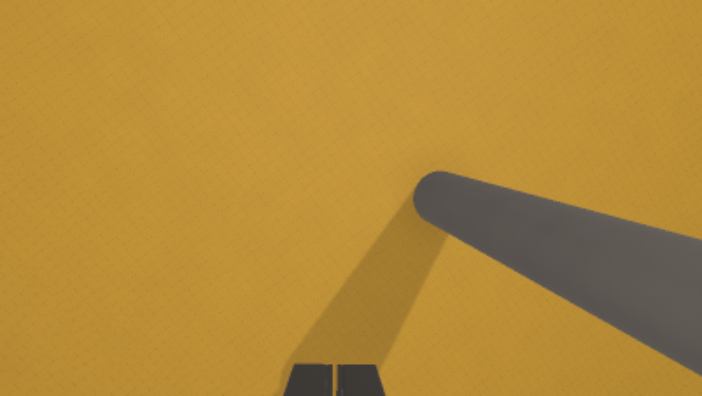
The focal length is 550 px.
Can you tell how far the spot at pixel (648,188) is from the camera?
100.5 centimetres
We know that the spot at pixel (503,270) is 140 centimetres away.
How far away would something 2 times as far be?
280 centimetres
